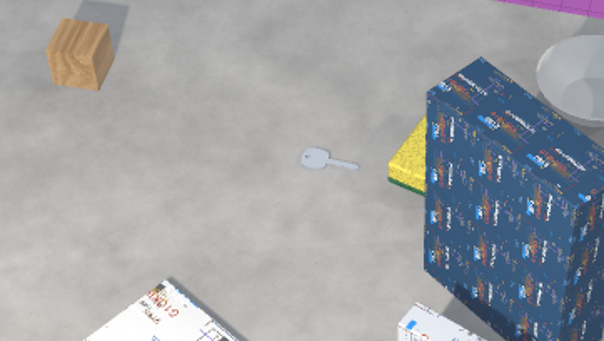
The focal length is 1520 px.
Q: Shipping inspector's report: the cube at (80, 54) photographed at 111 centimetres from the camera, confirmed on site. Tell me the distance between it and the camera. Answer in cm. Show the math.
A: Depth: about 111.0 cm (your figure)
No estimate is needed, so the answer is 111.0 cm.
